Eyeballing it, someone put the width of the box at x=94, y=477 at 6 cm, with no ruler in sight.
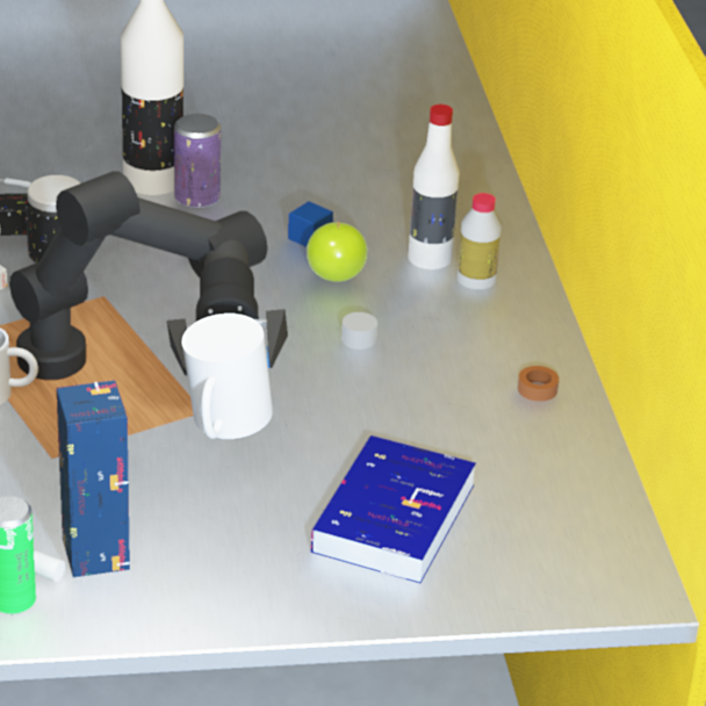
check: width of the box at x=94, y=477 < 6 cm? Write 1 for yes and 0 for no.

0

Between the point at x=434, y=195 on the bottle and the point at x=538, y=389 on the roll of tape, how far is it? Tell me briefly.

~34 cm

